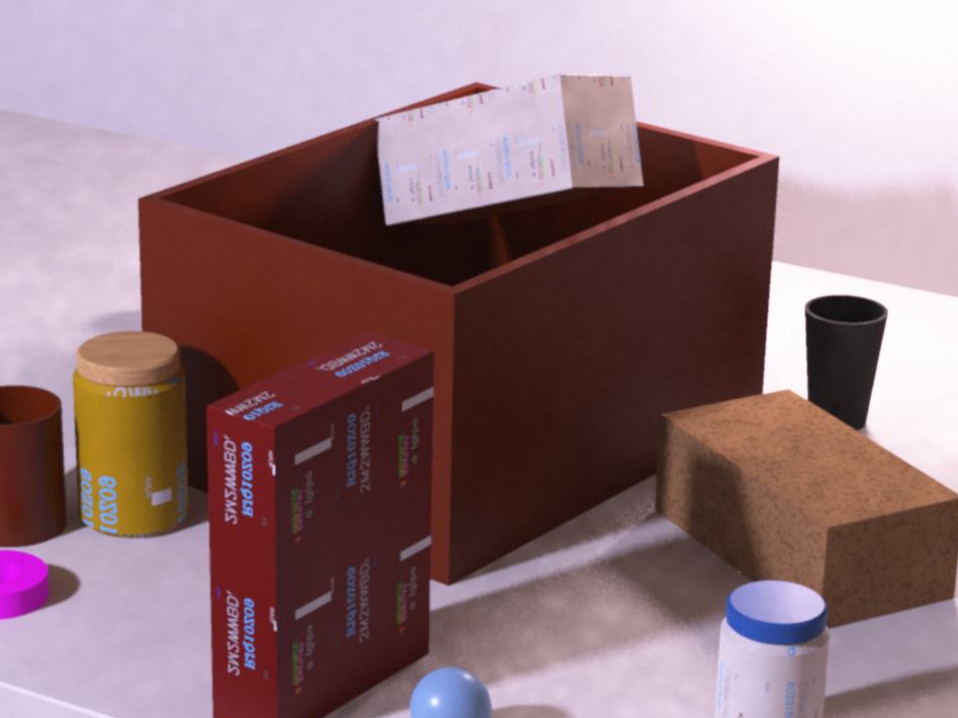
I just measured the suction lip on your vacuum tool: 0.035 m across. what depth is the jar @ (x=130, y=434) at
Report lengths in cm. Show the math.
Physical size ≈ 15.0 cm
Edges: (127, 331), (132, 537)
Size in pixels = sqrt((132 - 127)^2 + (537 - 331)^2) = 206 px
Focal length ≈ 2760 px
Distance = focal length * physical size / size in pixels = 2760 * 15.0 / 206 = 201.0 cm
